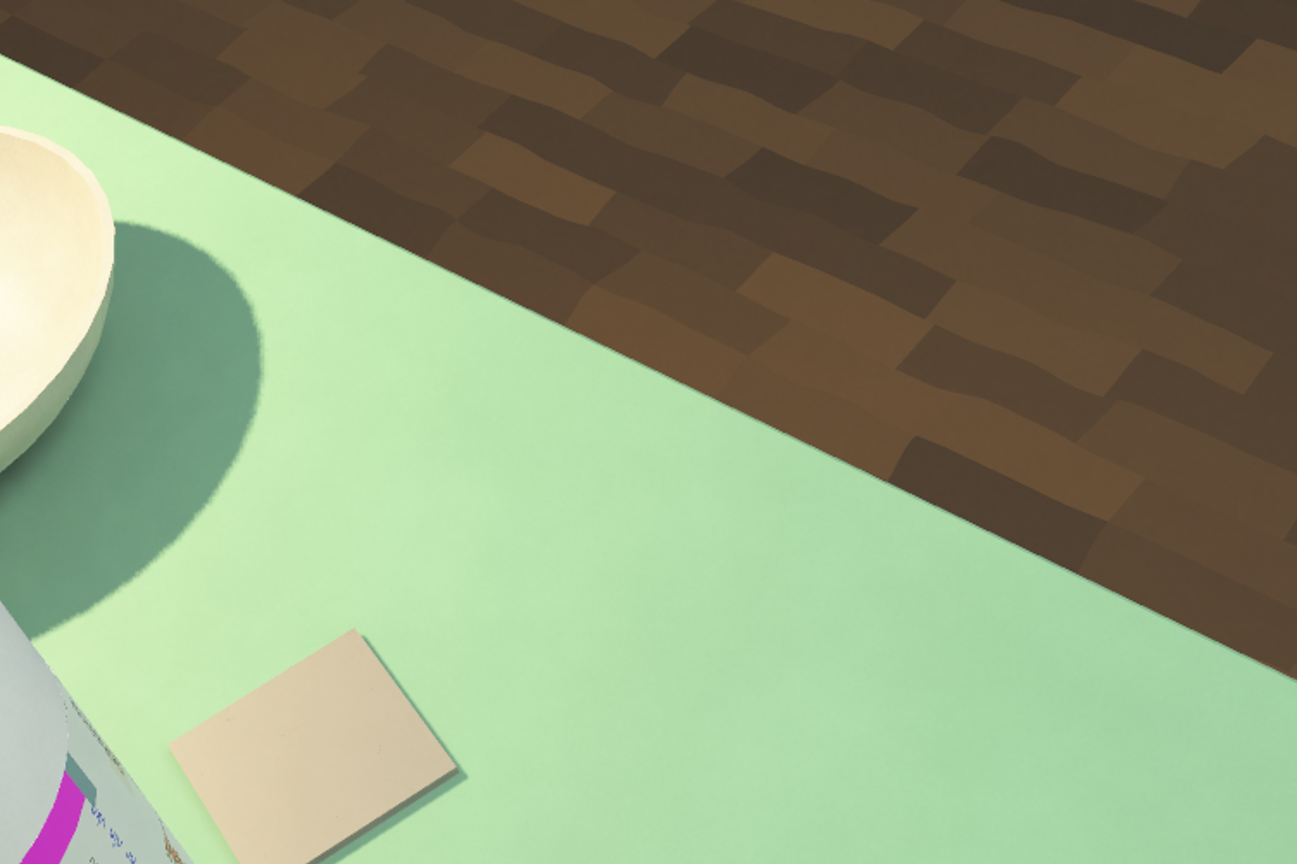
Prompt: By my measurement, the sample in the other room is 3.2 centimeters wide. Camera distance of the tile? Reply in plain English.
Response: Seen from the camera, the tile lies at a depth of 53.4 centimeters.

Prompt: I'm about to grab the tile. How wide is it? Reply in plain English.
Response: Width-wise, the tile comes in at 5.7 centimeters.

